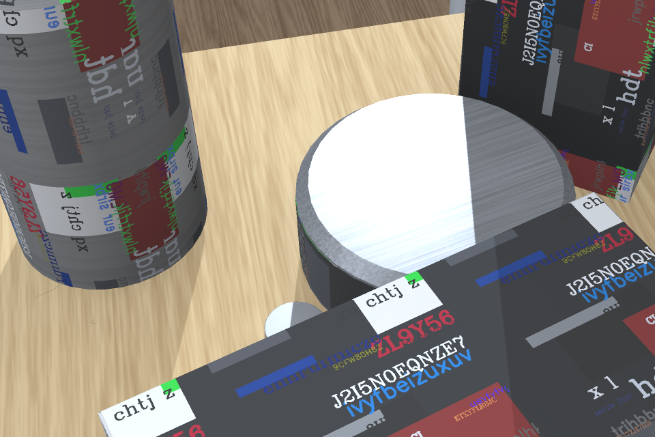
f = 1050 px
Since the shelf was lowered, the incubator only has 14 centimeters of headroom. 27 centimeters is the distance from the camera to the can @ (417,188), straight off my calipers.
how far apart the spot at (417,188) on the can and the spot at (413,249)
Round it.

The straight-line distance between the spot at (417,188) on the can and the spot at (413,249) is 2 centimeters.

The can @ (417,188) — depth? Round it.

The range from the camera to the can @ (417,188) is 27 centimeters.

